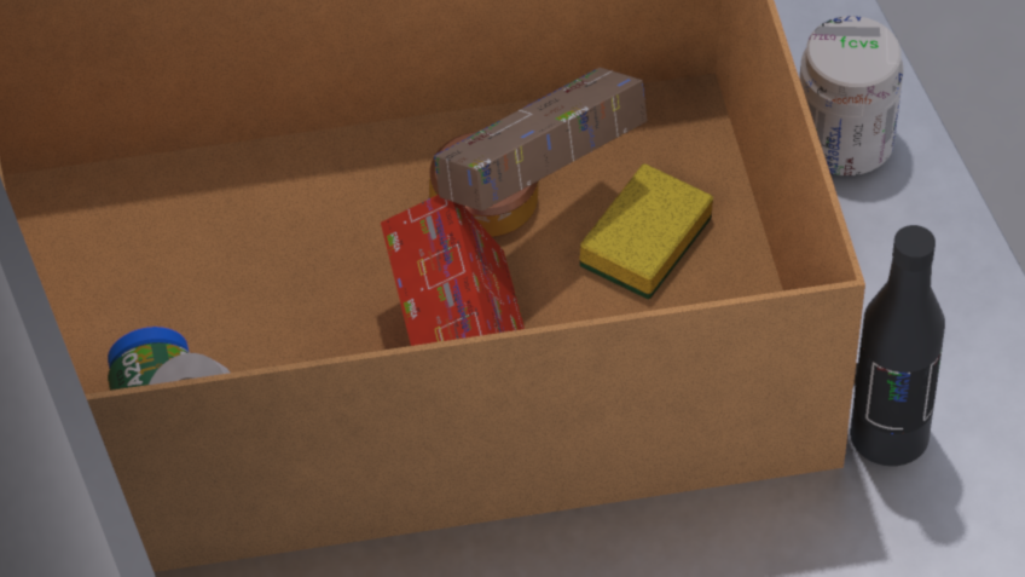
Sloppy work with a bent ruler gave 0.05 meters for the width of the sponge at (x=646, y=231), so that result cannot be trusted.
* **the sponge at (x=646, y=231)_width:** 0.07 meters
